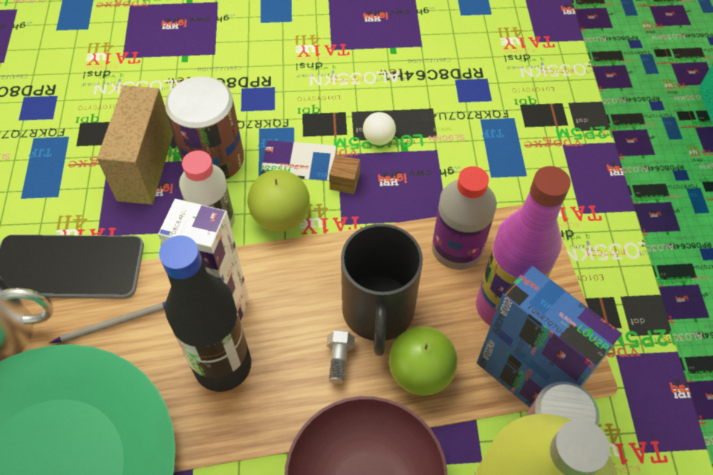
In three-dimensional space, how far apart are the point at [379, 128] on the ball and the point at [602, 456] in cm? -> 55
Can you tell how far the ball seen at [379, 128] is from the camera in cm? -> 90
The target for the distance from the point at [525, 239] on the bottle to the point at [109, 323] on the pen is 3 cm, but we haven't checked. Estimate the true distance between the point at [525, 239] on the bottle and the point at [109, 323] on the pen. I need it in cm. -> 44
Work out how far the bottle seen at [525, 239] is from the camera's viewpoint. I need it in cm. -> 66
